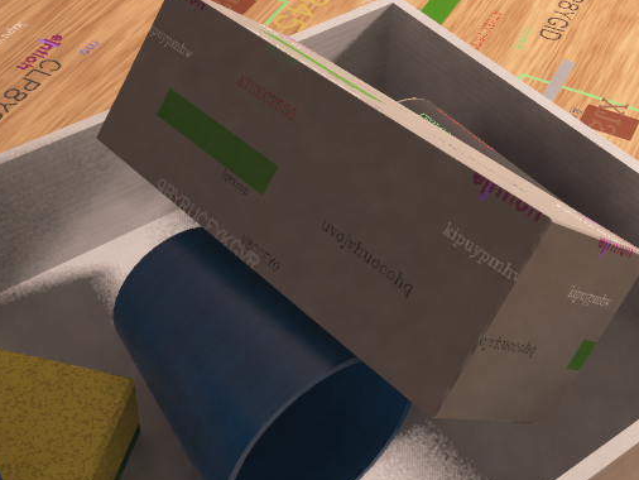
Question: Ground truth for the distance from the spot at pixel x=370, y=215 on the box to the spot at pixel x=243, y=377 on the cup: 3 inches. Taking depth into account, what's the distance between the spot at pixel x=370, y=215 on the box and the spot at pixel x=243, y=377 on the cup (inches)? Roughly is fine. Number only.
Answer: 3

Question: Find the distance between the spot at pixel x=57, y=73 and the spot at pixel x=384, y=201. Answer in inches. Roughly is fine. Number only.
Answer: 14

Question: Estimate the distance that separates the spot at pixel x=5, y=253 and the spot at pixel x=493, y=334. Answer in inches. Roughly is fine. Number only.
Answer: 11

